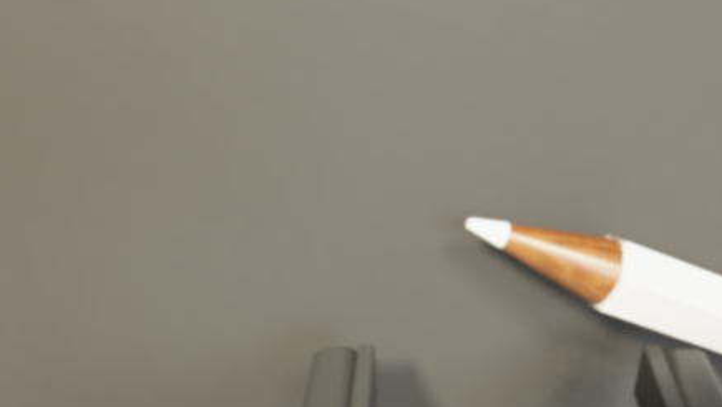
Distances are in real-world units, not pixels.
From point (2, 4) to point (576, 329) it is 8.6 cm.
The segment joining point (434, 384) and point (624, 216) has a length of 4.1 cm.
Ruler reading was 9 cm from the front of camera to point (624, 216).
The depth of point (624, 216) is 9 cm.
